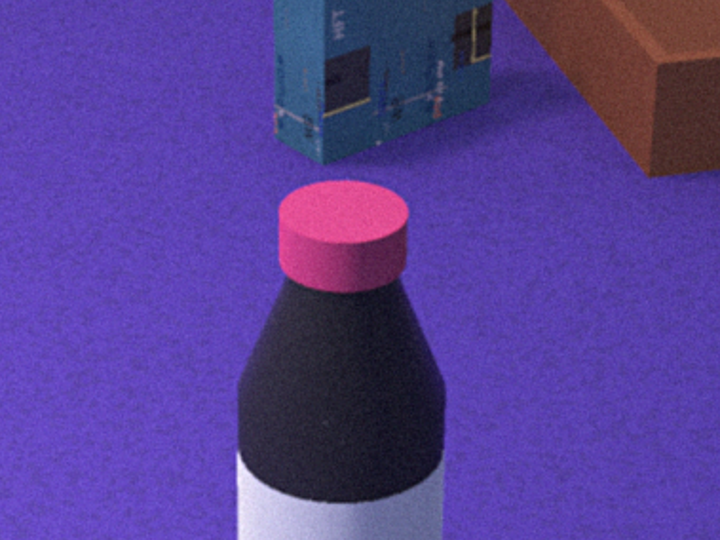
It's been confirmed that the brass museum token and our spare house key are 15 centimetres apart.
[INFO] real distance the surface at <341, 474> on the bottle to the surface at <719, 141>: 39.5 centimetres
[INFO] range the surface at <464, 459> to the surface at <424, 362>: 19 centimetres
